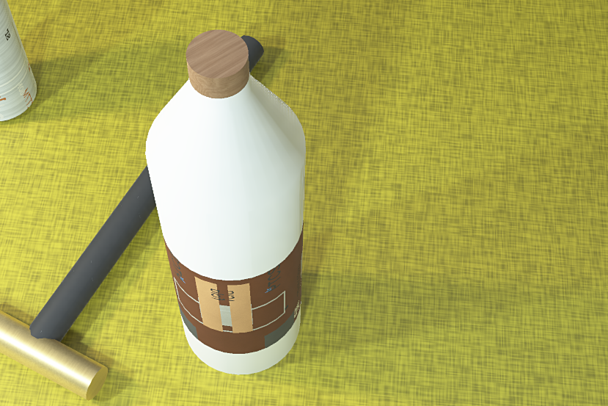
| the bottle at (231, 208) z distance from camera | 512 millimetres |
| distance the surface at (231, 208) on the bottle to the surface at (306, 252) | 260 millimetres |
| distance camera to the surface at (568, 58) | 870 millimetres |
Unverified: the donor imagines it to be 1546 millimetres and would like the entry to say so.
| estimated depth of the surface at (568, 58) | 870 millimetres |
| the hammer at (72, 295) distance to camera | 717 millimetres |
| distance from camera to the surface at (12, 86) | 792 millimetres |
